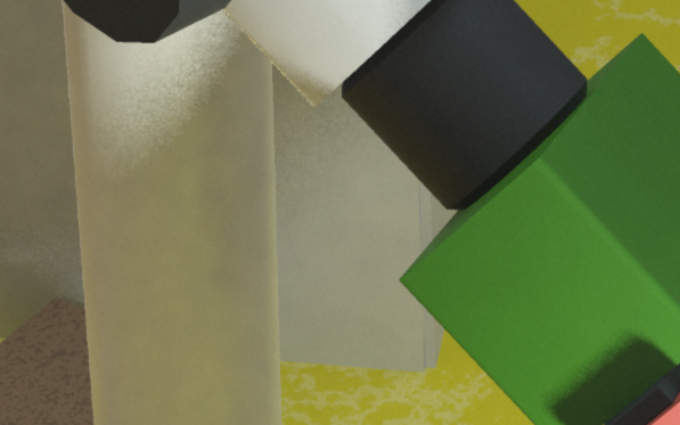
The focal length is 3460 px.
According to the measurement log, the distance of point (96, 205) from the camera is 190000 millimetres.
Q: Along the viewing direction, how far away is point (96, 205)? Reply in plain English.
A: 190000 millimetres can't be right. It looks like about 1110 millimetres.
